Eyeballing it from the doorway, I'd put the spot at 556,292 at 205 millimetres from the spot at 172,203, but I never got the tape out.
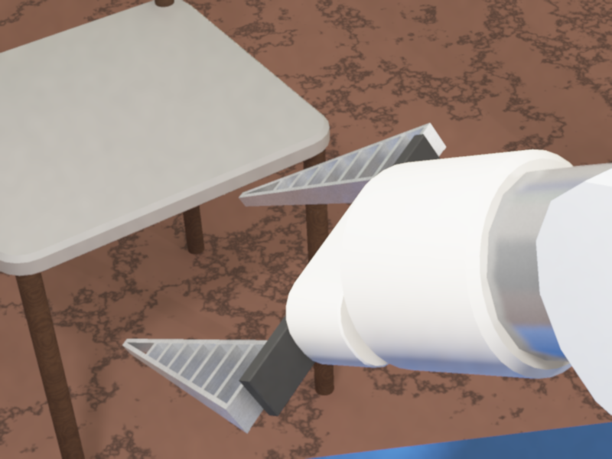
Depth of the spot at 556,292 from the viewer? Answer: 359 millimetres, roughly.
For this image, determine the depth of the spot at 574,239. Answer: It's 342 millimetres away.
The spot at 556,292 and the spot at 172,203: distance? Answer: Close to 1089 millimetres.
